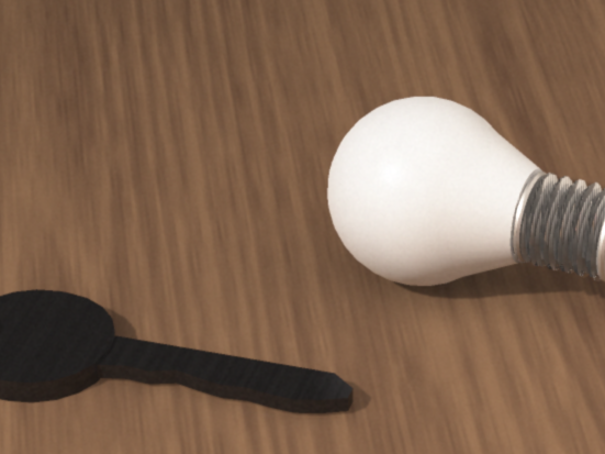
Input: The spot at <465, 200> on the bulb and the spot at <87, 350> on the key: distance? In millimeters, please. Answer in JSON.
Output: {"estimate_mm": 50}
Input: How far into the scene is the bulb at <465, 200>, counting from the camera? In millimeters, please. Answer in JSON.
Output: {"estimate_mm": 355}
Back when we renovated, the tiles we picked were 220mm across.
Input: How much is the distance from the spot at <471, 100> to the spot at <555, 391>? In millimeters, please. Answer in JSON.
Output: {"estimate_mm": 70}
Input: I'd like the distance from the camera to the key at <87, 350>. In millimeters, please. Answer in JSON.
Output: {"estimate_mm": 354}
